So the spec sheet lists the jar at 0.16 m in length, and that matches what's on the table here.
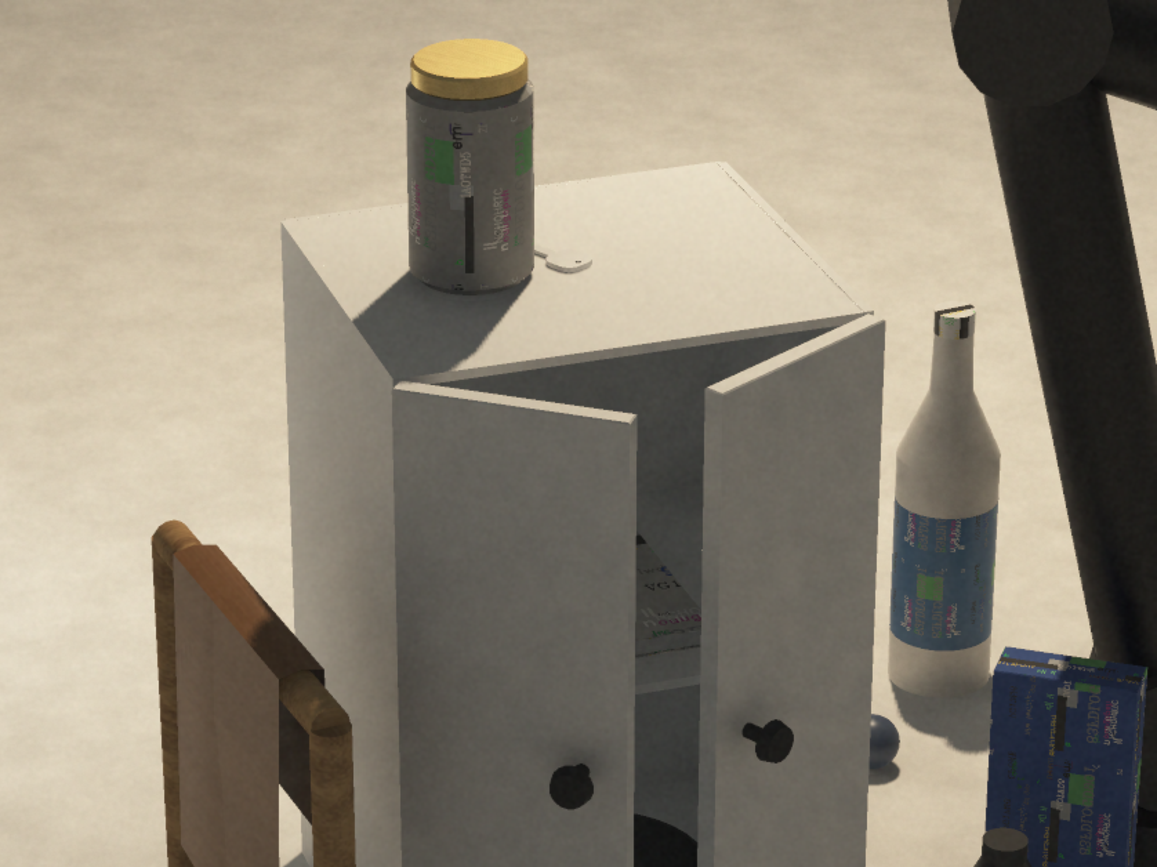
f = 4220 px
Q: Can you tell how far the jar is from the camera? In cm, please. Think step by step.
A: Actual size = 16.0 cm (from the question)
Endpoints: (470, 39), (470, 294)
Apparent size = 294 - 39 = 255 px
Distance from the camera = focal length × actual size / apparent size = 4220 × 16.0 / 255 = 264.8 cm
